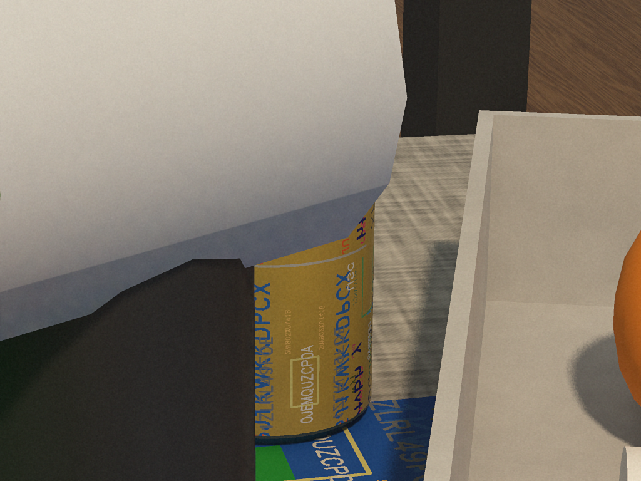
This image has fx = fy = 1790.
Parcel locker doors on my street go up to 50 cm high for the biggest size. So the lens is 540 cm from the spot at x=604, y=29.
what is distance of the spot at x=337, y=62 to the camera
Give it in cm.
37.8 cm

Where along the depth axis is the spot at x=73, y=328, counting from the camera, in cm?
37.3 cm

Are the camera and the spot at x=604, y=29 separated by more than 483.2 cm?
yes

